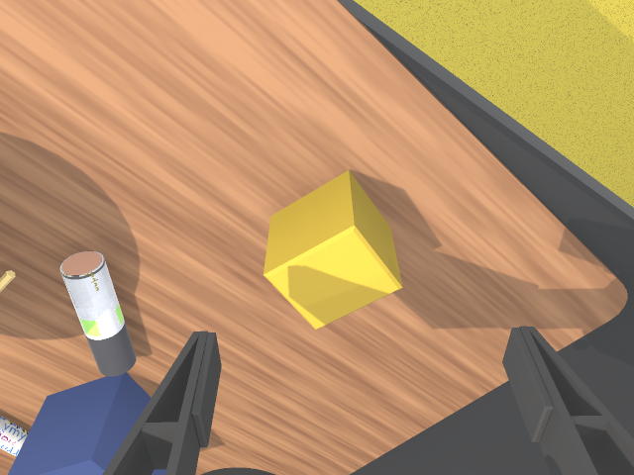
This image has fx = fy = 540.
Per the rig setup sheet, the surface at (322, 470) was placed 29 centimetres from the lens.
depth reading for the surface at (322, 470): 29 centimetres
